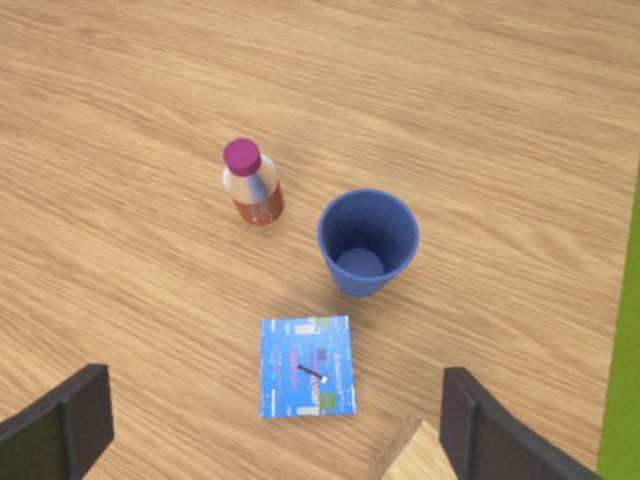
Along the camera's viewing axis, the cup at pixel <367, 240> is 34 centimeters out.
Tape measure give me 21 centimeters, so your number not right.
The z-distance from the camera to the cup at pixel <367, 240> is 21 centimeters.
